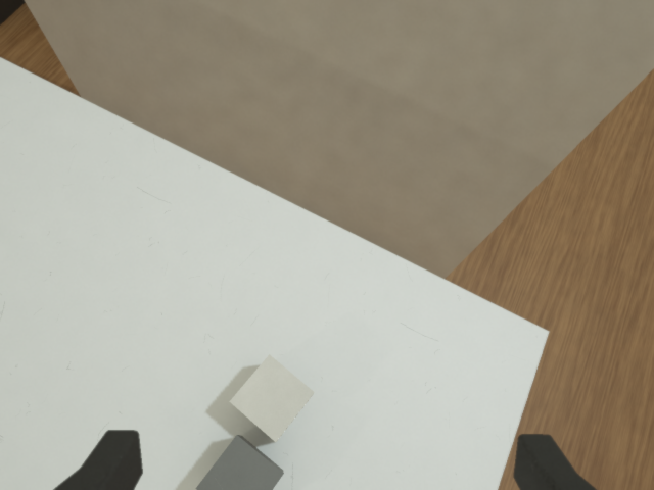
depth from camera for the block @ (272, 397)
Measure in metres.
About 0.365m
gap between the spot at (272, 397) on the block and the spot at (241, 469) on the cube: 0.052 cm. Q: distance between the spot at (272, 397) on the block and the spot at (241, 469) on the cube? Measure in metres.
About 0.052m, going by the photo. Is 0.052 cm a typo?
